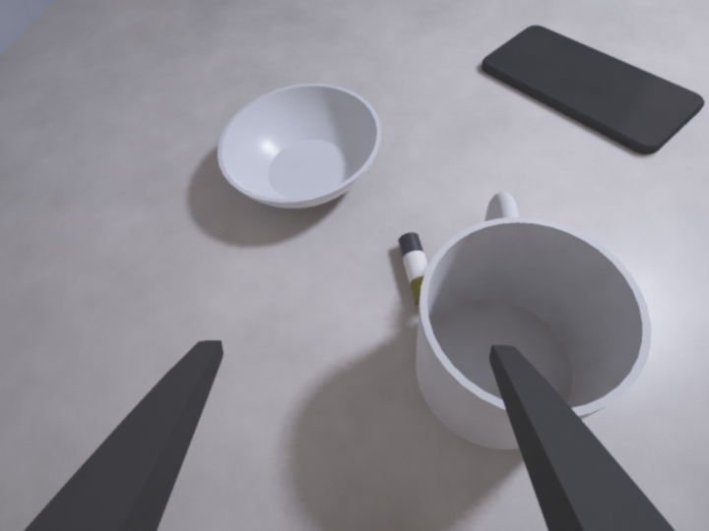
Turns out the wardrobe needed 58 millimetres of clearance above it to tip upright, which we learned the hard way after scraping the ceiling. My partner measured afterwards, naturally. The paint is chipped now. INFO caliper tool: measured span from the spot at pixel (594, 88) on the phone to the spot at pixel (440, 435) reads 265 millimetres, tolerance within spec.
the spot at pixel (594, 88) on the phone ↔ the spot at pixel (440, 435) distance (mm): 265
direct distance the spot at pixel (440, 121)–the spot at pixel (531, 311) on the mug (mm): 160
